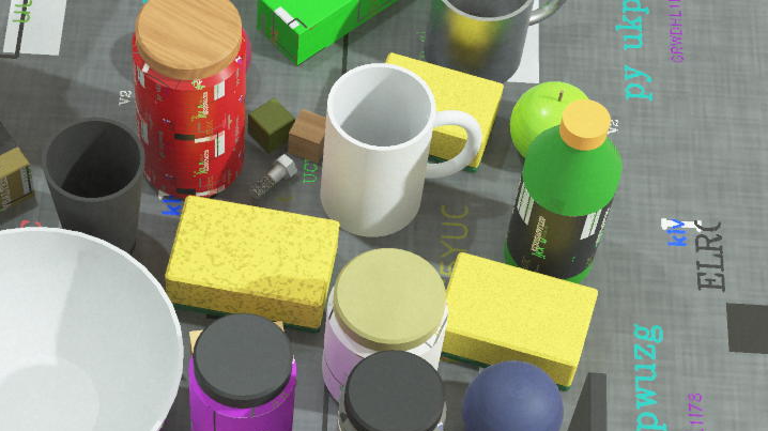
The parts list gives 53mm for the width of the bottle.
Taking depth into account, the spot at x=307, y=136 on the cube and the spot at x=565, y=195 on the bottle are 185mm apart.
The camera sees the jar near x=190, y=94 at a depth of 1047mm.
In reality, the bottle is 53mm wide.
